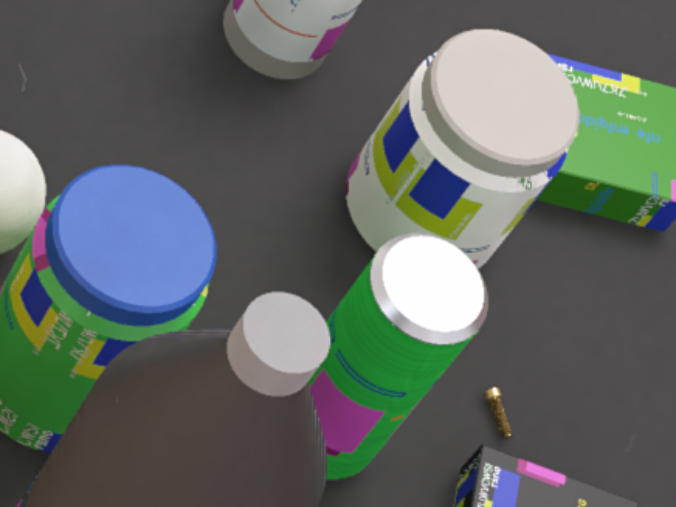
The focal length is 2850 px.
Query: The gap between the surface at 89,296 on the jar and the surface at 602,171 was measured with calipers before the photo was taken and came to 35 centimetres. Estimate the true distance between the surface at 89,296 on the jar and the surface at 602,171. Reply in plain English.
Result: It comes to 35 centimetres.
